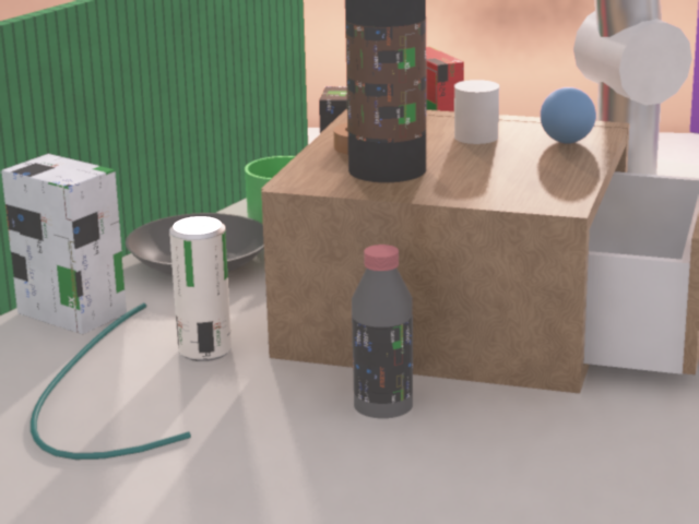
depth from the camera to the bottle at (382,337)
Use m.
1.32

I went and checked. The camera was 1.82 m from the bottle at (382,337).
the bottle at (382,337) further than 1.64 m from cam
yes

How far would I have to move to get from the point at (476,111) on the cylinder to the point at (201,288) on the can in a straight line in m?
0.46

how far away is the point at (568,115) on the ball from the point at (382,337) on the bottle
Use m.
0.46

